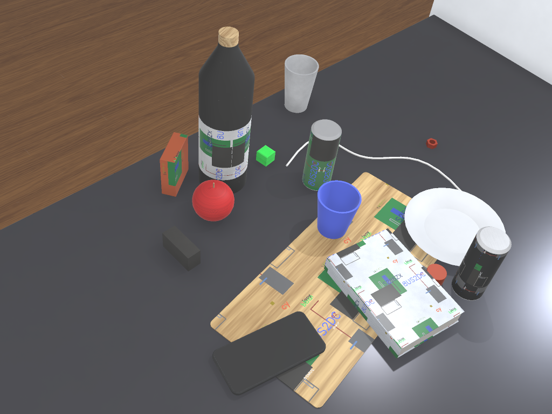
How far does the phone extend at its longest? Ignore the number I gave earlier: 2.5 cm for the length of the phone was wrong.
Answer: 15.8 cm.
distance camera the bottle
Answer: 99.6 cm.
